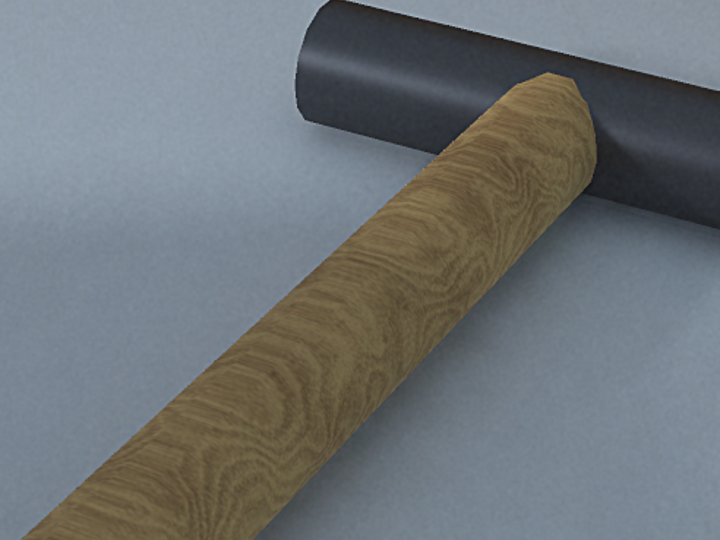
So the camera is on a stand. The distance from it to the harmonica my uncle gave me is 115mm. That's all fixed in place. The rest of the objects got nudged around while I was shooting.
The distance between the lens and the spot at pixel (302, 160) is 524mm.
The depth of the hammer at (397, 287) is 434mm.
